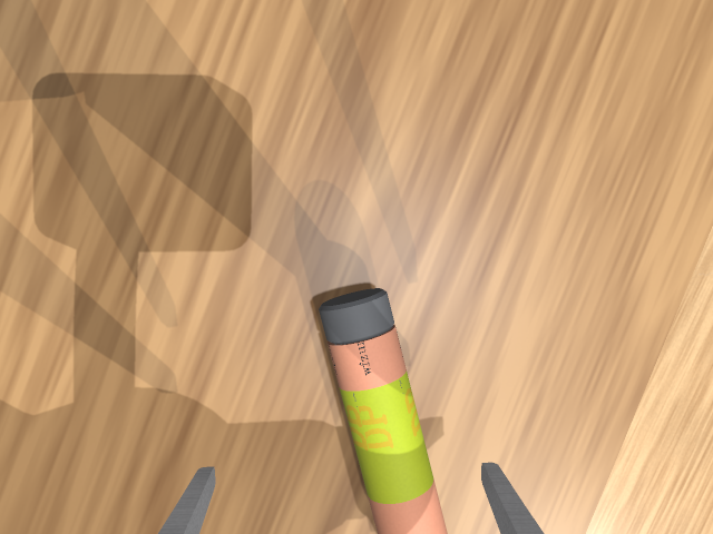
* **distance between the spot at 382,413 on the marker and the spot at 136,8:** 125 mm
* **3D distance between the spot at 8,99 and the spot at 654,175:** 181 mm
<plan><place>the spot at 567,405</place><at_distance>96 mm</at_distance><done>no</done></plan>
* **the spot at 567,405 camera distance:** 167 mm
